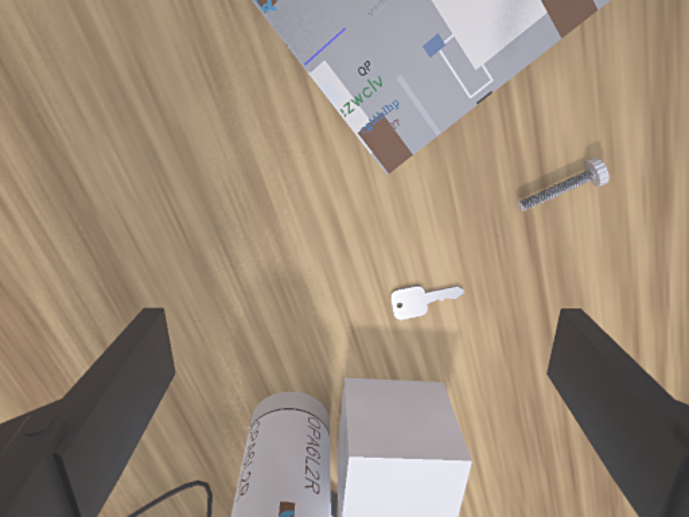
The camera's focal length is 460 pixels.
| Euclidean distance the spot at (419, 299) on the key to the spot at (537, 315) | 7.3 centimetres |
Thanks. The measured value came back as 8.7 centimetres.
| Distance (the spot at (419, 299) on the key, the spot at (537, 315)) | 8.7 centimetres |
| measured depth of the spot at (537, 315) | 32.6 centimetres |
